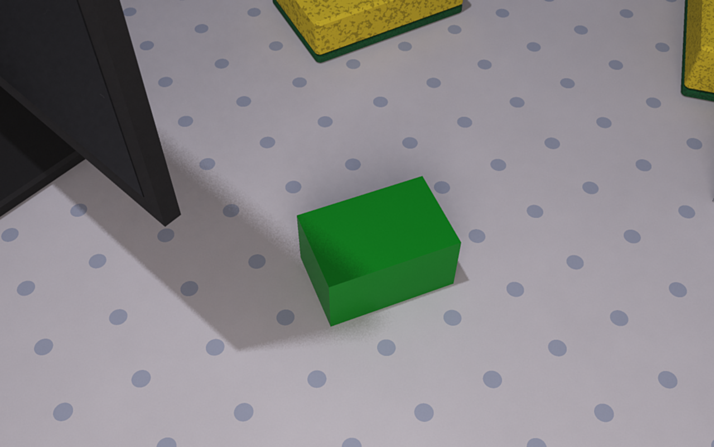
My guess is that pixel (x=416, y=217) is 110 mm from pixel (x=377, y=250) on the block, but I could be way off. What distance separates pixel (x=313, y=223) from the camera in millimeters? 397 mm
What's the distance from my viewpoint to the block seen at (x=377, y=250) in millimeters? 388 mm
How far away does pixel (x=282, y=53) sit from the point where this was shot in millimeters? 525 mm
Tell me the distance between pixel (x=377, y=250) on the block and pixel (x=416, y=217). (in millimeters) 28 mm
